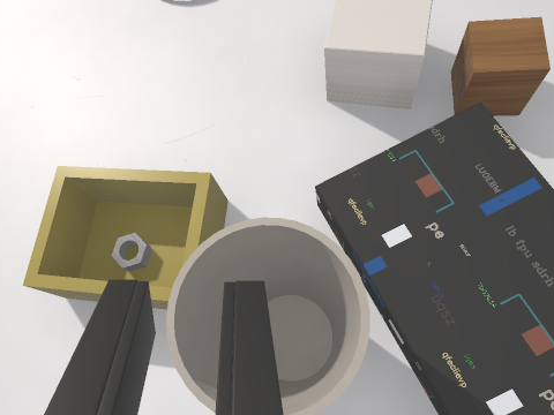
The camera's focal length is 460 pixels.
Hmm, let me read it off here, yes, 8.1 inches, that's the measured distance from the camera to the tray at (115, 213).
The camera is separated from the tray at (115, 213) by 8.1 inches.
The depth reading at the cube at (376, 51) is 6.9 inches.
